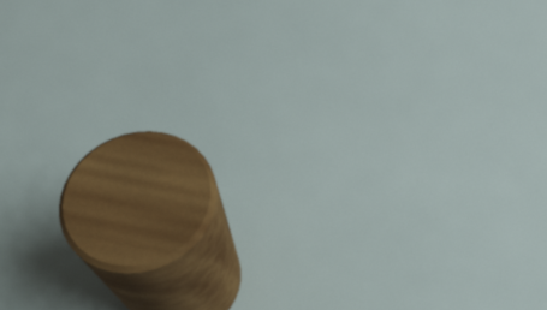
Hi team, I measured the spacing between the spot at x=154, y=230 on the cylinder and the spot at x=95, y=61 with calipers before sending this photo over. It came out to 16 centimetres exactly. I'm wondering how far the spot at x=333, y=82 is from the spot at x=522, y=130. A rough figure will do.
9 centimetres
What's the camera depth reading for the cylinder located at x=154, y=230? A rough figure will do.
20 centimetres
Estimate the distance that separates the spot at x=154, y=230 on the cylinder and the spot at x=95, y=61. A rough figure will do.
16 centimetres
